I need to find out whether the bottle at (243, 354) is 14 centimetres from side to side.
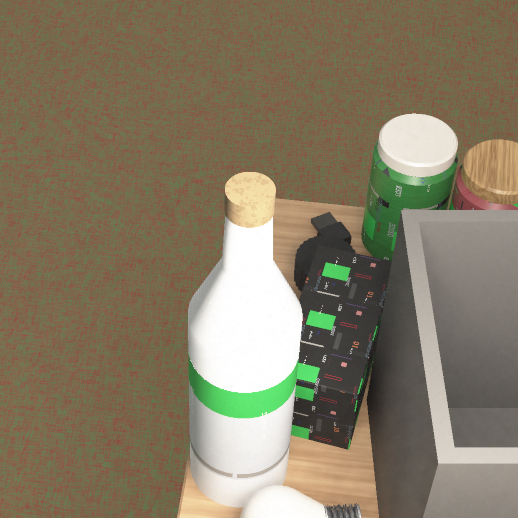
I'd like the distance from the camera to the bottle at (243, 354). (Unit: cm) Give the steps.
Real size: about 7.3 cm
Edge pixels: (188, 339), (299, 339)
Size in pixels = 299 - 188 = 111 px
Focal length: about 1190 px
Distance from the camera = focal length * real size / size in pixels = 1190 * 7.3 / 111 = 78.3 cm
